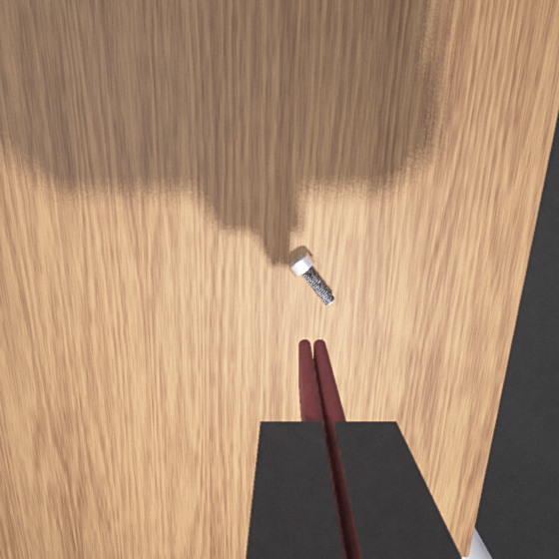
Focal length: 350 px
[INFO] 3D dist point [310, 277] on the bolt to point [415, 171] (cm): 8.6
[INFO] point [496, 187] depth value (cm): 20.7
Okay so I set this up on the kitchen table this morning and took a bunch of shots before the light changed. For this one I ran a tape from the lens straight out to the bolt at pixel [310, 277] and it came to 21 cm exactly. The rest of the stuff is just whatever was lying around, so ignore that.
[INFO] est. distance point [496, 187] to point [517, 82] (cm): 5.6
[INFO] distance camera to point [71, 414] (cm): 24.9
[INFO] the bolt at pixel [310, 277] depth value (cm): 21
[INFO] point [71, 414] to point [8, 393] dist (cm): 4.5
